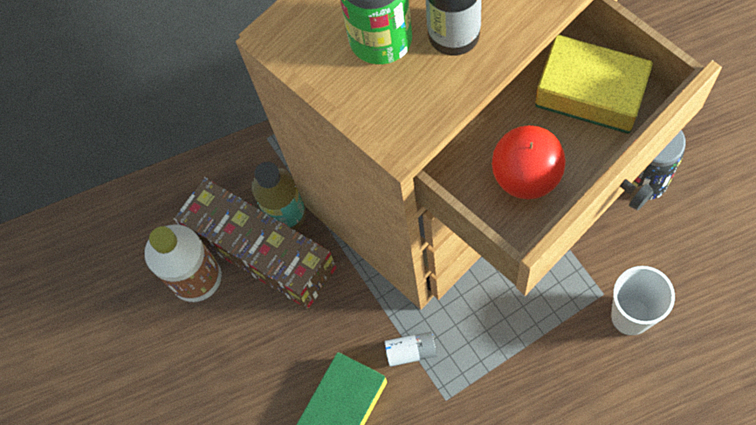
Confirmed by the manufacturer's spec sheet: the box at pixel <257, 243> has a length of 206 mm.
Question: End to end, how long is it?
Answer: 206 mm

